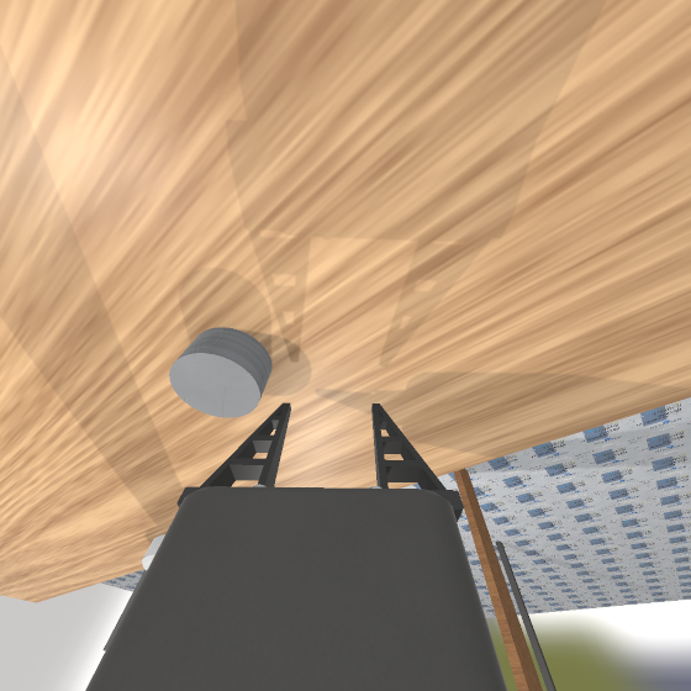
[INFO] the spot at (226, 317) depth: 5 in.
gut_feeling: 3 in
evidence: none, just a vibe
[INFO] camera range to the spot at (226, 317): 5 in.
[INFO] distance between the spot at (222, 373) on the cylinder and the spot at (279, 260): 2 in.
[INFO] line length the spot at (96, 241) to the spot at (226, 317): 2 in.
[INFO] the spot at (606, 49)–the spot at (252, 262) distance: 5 in.
